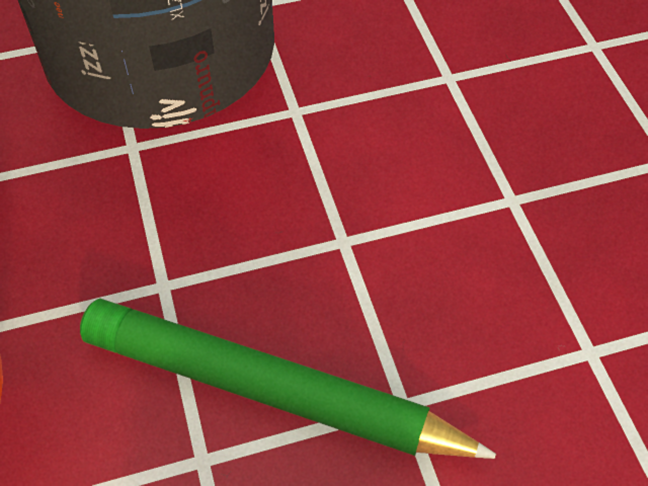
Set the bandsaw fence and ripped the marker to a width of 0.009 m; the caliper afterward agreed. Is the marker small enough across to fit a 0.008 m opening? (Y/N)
N
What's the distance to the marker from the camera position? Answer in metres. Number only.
0.164
